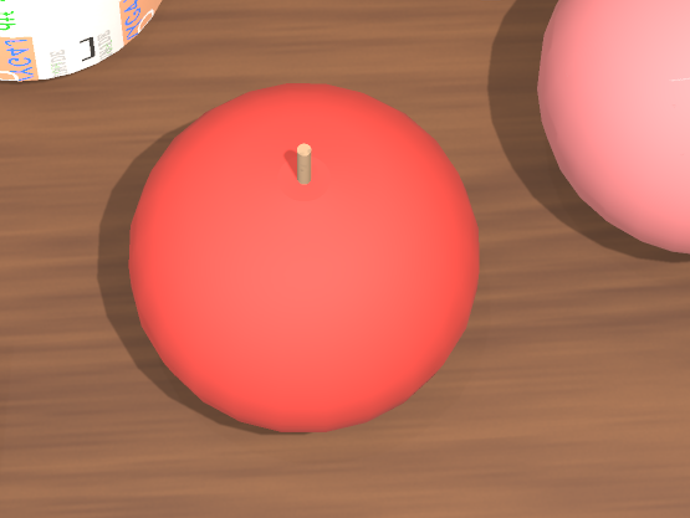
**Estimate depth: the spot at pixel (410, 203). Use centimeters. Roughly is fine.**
Close to 51 cm.

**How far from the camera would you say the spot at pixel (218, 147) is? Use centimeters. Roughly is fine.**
About 51 cm from the camera.

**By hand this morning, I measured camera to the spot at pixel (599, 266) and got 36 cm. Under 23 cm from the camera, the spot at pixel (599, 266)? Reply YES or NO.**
NO

